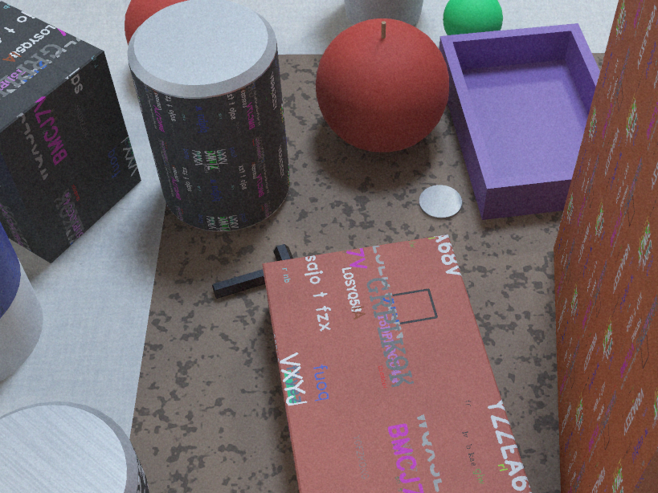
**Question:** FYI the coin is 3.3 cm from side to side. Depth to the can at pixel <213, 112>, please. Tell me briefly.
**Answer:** 59.3 cm from the camera.

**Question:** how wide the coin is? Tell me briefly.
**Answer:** 3.3 cm

